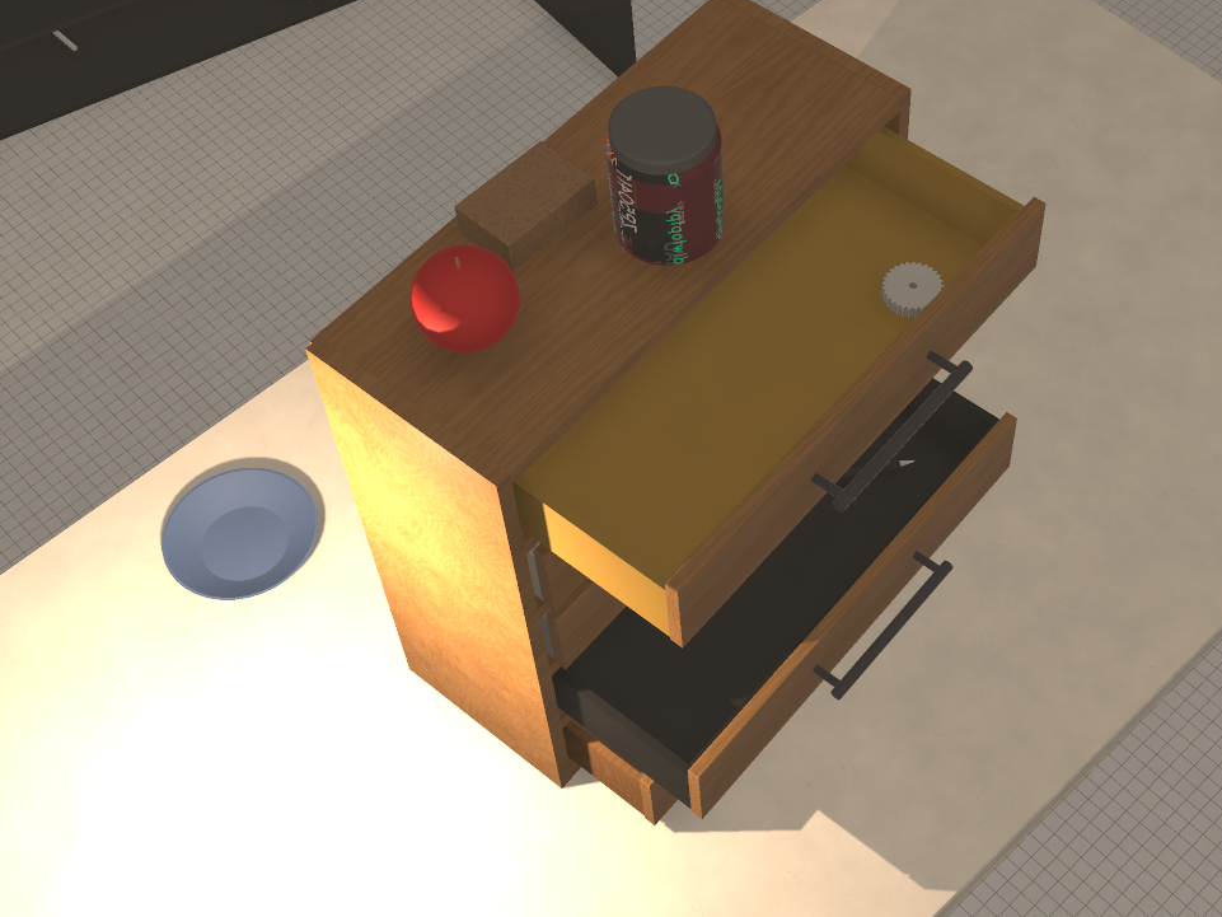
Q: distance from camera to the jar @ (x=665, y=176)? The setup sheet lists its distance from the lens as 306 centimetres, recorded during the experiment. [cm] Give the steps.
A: Distance ~ 306.0 cm (given)
So the depth is 306.0 cm.
